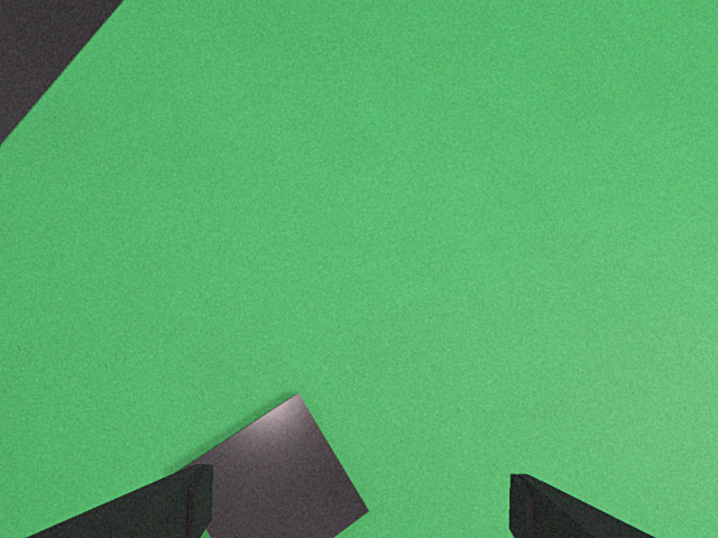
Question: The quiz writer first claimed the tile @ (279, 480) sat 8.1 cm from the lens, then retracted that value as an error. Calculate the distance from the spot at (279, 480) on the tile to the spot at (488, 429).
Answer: About 13.1 cm.

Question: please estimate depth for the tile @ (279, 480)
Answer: Roughly 27.9 cm.

